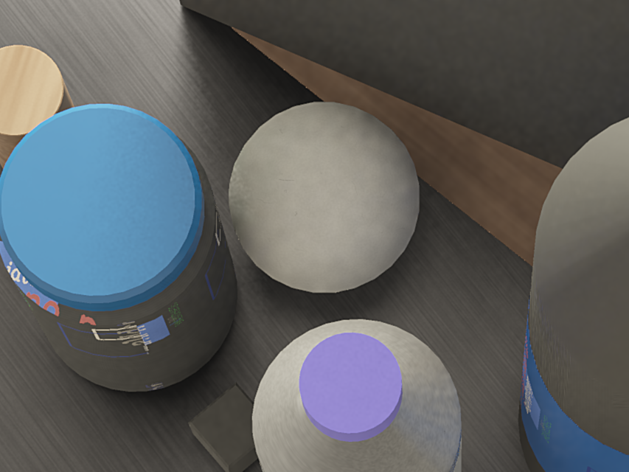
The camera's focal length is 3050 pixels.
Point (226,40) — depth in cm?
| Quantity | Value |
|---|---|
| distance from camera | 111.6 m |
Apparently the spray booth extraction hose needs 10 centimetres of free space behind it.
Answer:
About 111.6 centimetres, going by the photo. Is 111.6 m a typo?
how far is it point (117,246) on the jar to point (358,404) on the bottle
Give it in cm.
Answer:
approx. 11.7 centimetres
